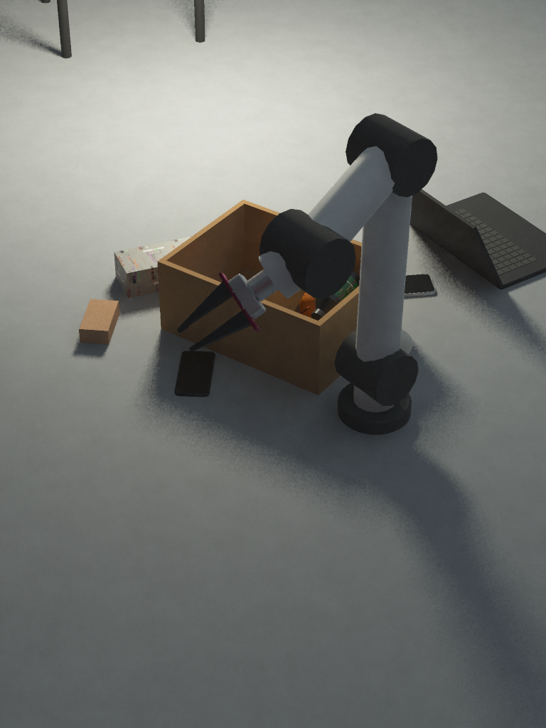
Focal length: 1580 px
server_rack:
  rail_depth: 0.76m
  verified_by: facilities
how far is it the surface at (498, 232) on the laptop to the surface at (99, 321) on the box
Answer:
about 0.96m
